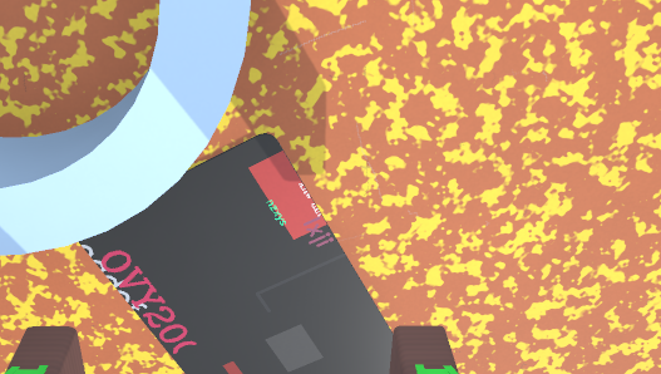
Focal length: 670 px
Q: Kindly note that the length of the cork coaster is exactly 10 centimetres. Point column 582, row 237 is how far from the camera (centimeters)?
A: 16.8
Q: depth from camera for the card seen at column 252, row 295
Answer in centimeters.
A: 16.7
